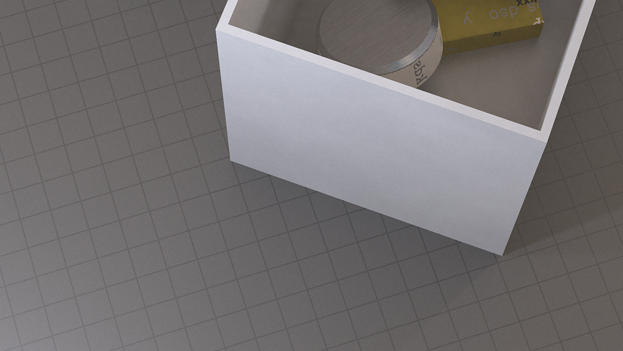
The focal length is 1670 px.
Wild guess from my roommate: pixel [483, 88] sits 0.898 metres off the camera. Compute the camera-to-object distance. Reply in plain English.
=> Pixel [483, 88] is at a depth of 1.184 metres.
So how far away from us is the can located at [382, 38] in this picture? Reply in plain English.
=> Relative to the camera, the can located at [382, 38] sits at a depth of 1.123 metres.
